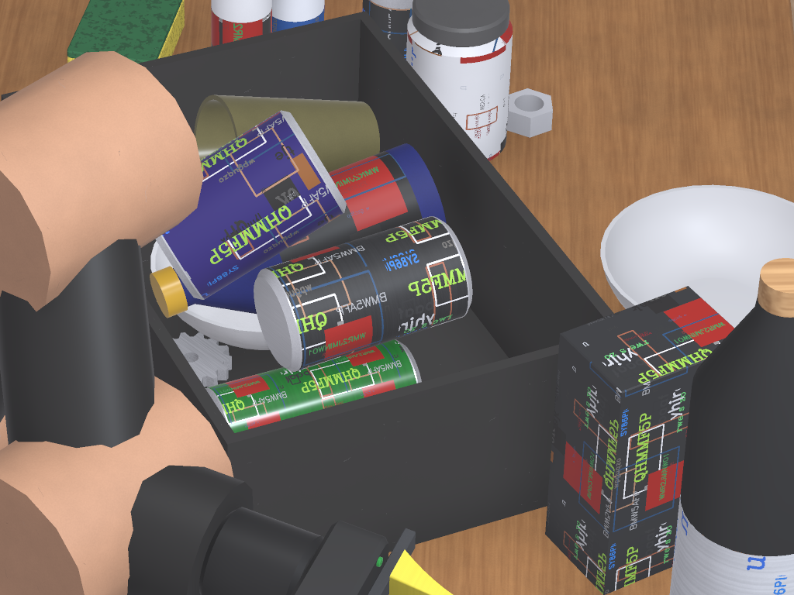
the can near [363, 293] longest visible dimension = 0.13 m
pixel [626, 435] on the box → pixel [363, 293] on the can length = 0.21 m
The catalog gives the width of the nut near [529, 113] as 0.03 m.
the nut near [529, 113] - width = 0.03 m
